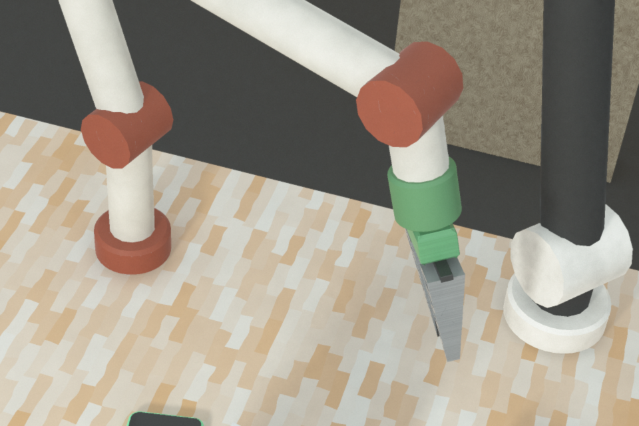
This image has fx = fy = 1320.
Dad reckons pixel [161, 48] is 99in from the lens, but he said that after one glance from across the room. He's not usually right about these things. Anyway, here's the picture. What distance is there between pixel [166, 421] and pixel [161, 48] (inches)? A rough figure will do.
A straight line from pixel [166, 421] to pixel [161, 48] would be 82in long.
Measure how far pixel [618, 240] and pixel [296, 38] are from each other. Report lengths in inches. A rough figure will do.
The 3D distance between pixel [618, 240] and pixel [296, 38] comes to 16in.
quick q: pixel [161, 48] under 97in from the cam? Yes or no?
No
